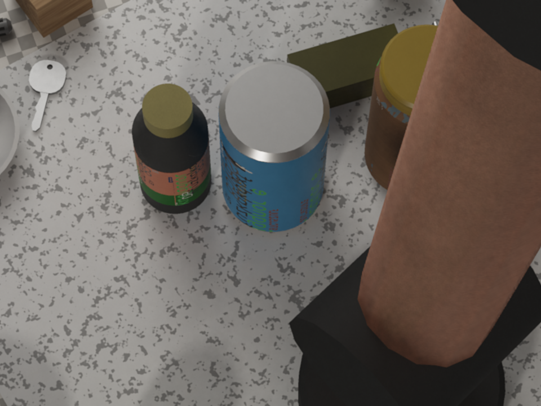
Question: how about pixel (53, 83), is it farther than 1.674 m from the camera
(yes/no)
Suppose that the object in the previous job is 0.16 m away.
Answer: No

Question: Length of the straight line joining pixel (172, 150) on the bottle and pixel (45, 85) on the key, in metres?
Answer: 0.152 m

